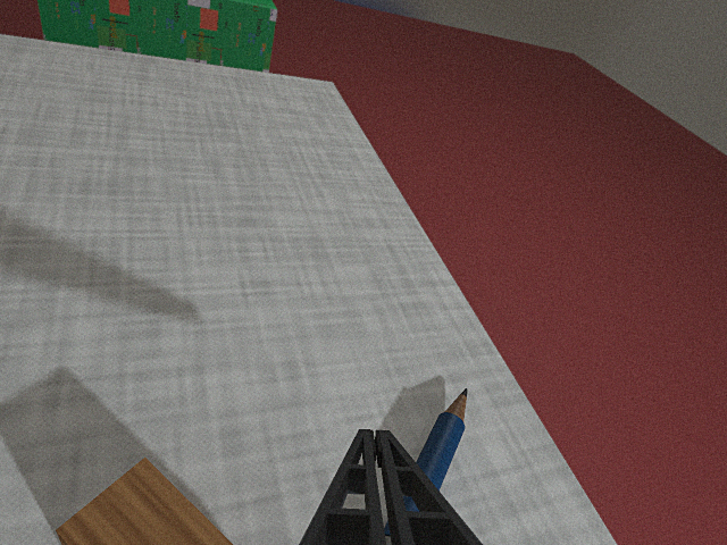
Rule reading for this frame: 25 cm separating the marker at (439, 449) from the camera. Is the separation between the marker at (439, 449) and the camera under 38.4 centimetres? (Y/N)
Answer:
Y.
